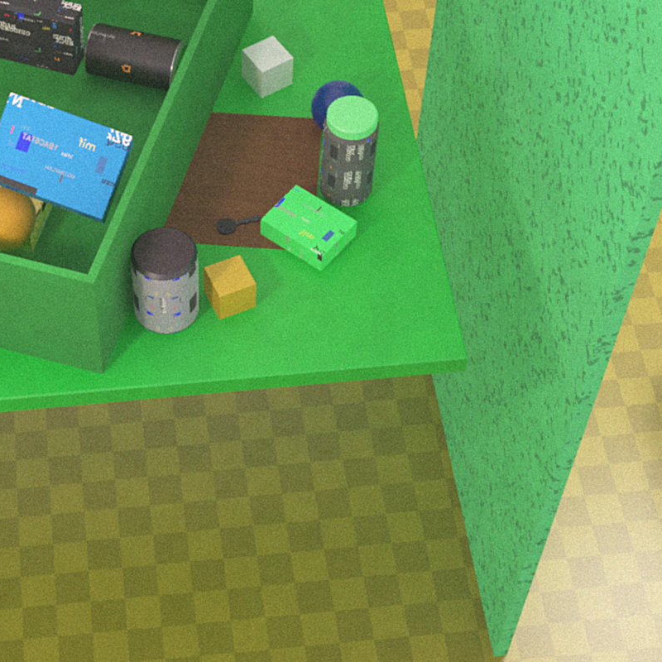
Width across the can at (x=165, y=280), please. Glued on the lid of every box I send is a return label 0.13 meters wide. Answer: In reality, the can at (x=165, y=280) is 0.07 meters wide.
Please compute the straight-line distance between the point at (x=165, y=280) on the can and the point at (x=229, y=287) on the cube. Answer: Straight-line distance, the point at (x=165, y=280) on the can to the point at (x=229, y=287) on the cube: 0.1 meters.
